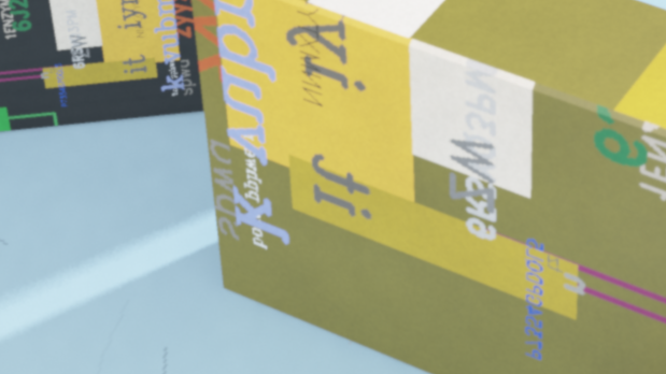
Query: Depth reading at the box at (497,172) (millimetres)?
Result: Estimated at 351 mm.
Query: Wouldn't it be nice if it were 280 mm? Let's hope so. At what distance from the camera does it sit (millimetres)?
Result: Depth: 351 mm.
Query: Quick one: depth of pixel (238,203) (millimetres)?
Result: It's 391 mm away.
